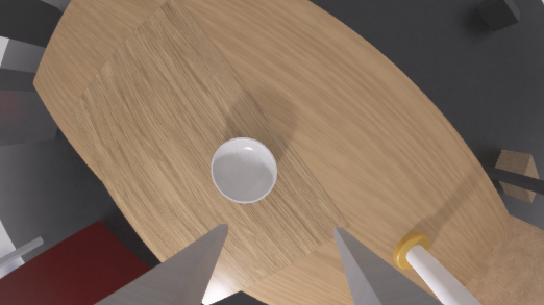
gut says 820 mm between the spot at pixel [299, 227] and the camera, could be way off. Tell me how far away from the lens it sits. about 391 mm
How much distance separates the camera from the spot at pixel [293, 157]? about 375 mm
